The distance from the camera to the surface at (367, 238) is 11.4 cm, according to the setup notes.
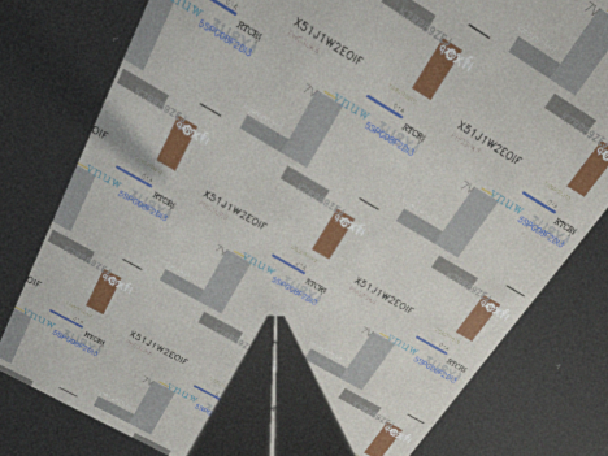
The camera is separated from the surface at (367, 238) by 11.4 cm.
